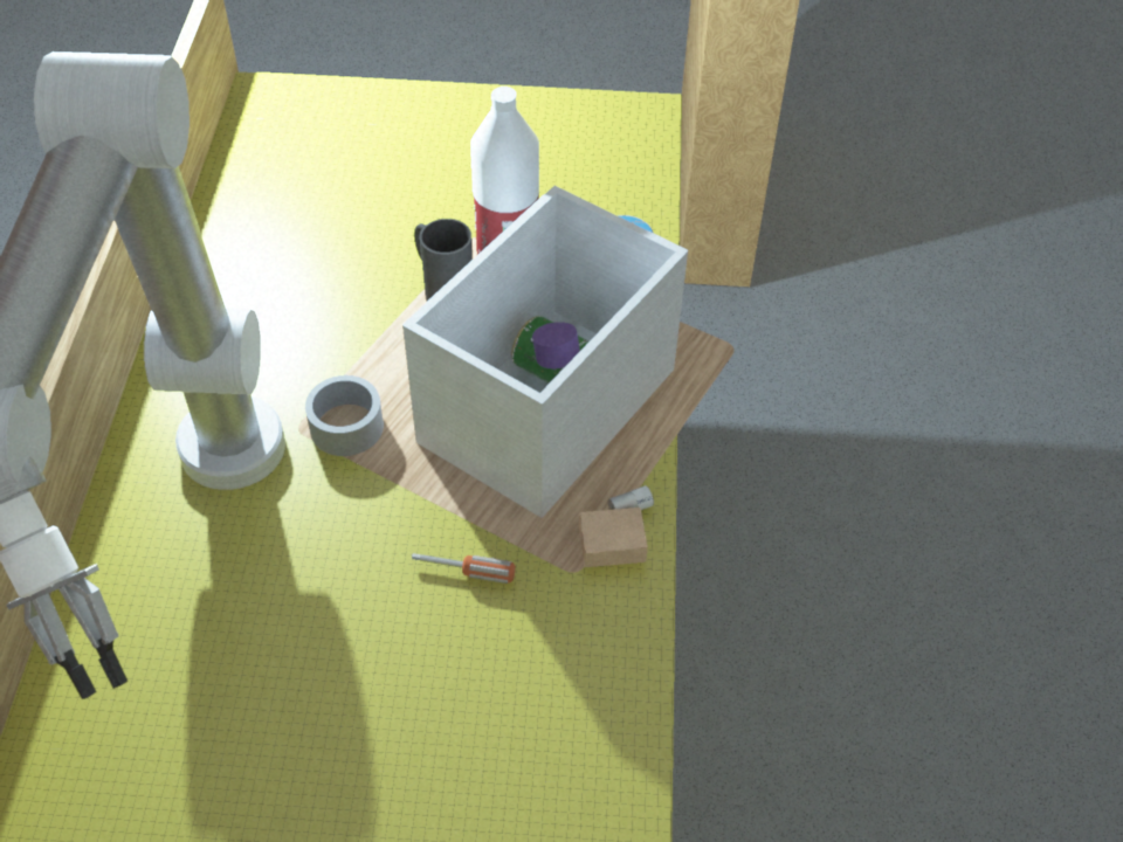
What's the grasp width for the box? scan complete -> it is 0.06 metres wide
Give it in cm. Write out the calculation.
Physical span = 6.0 cm, as given
No estimate is needed, so the answer is 6.0 cm.
